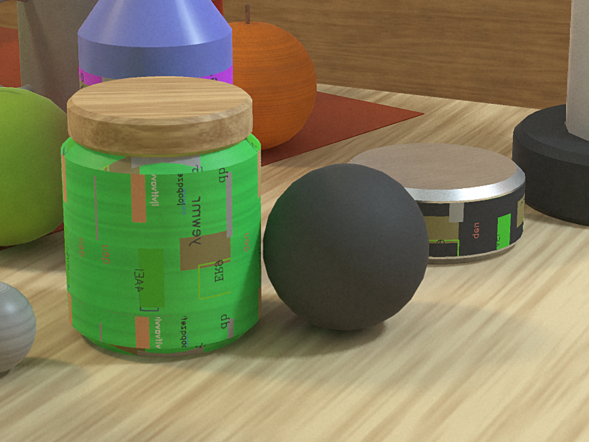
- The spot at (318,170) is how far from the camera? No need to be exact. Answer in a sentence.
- The spot at (318,170) has a depth from the camera of 69 cm.
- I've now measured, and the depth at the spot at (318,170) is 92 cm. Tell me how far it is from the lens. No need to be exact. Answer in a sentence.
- The camera sees the spot at (318,170) at a depth of 92 cm.
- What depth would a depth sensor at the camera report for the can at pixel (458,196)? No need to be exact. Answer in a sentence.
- The z-distance from the camera to the can at pixel (458,196) is 102 cm.
